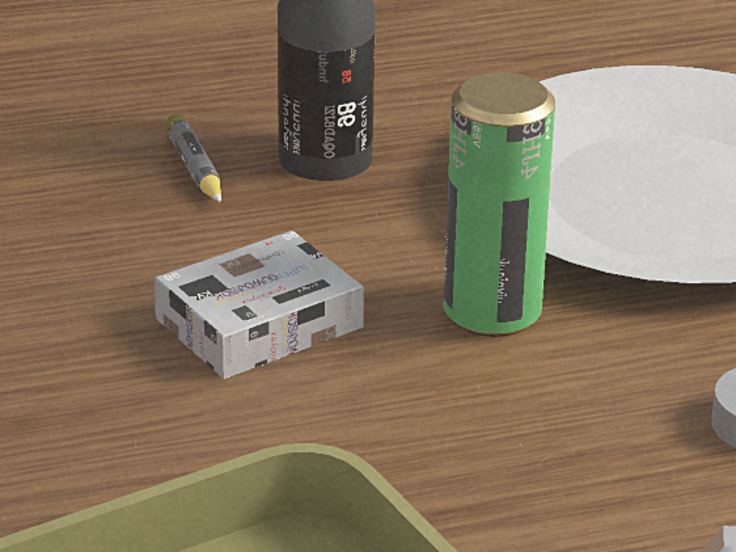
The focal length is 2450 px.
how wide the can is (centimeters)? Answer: 5 centimeters
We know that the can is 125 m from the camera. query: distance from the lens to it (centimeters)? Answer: It looks closer to 125 centimeters, so I'd double-check that 125 m.
